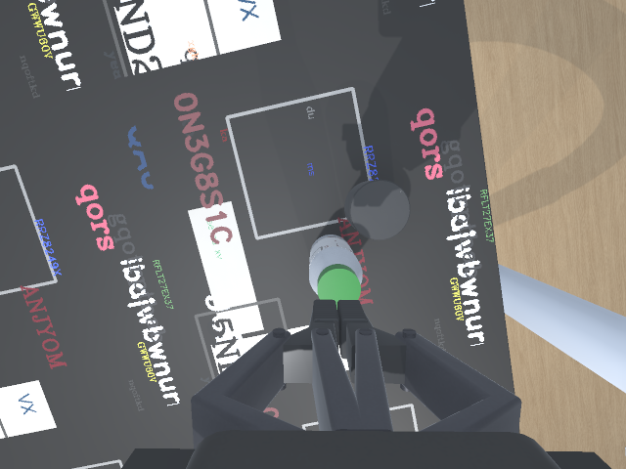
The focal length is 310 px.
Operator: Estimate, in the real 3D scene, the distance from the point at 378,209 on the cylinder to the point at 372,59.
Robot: approximately 147 mm
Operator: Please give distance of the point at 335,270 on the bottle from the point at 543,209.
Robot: approximately 1339 mm
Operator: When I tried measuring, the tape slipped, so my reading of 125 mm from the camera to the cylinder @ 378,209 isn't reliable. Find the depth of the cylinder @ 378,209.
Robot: approximately 266 mm
